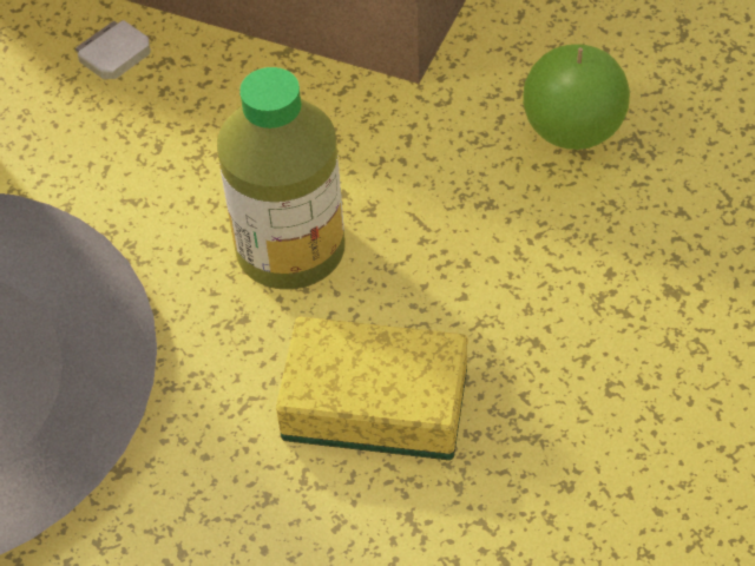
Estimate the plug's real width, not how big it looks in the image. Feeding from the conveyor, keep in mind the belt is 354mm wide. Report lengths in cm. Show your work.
Distance ≈ 98.9 cm
Edge pixels: (88, 68), (139, 32)
Size in the image = √((139 − 88)² + (68 − 32)²) = 62 px
Focal length ≈ 1600 px
True size = distance × size in the image / focal length = 98.9 × 62 / 1600 = 3.8 cm
